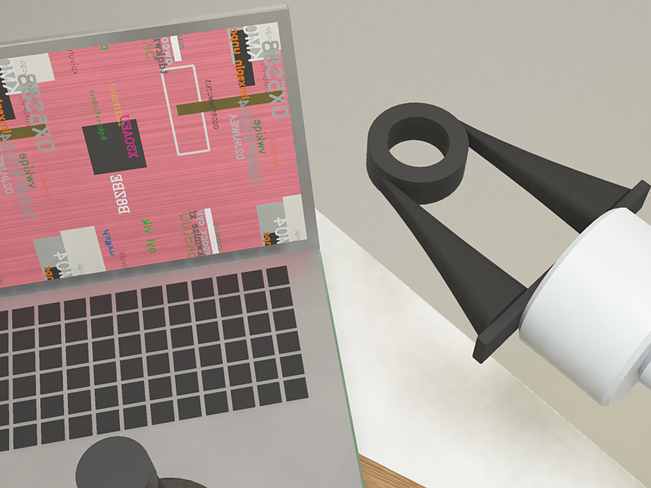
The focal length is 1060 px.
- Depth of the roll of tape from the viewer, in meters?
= 0.548
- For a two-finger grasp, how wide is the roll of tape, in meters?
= 0.05
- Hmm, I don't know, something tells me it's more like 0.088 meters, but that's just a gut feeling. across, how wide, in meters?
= 0.05
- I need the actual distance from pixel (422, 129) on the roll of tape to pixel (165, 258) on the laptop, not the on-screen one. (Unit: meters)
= 0.324
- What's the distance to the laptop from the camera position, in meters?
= 0.803
